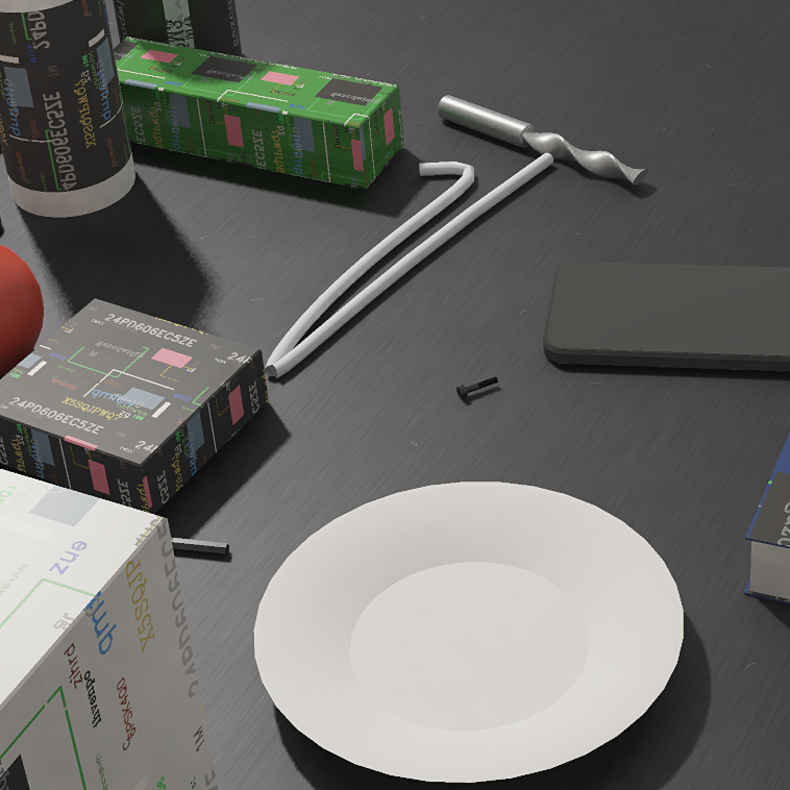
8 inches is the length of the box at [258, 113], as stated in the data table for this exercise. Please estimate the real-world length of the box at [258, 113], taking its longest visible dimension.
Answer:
8 inches
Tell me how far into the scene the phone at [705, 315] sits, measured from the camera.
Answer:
approx. 50.7 inches
